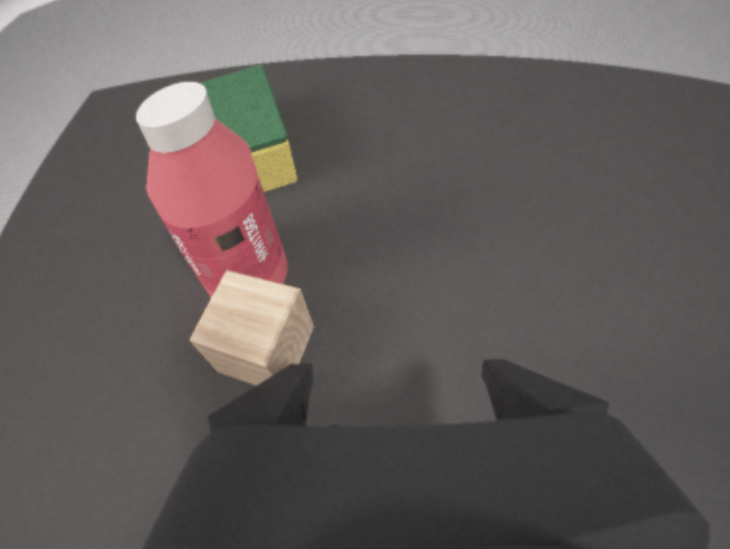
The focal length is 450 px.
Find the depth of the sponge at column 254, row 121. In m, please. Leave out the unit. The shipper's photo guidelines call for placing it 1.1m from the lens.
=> 0.27
